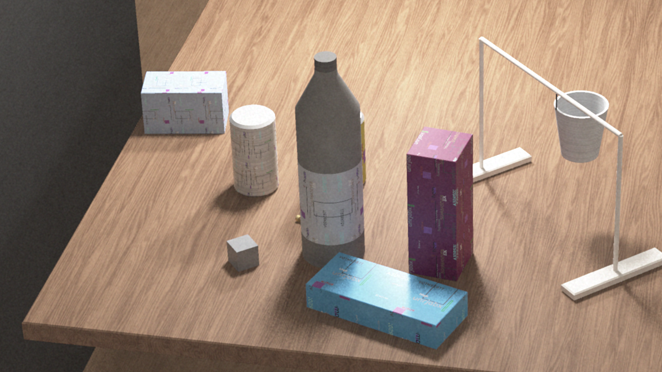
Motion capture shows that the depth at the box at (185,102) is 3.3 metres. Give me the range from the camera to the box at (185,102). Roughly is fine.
3.3 metres
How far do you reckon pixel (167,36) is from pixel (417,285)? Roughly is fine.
2.5 metres
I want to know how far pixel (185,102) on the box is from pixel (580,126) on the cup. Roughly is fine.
0.7 metres
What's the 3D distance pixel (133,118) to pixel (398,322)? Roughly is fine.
1.6 metres
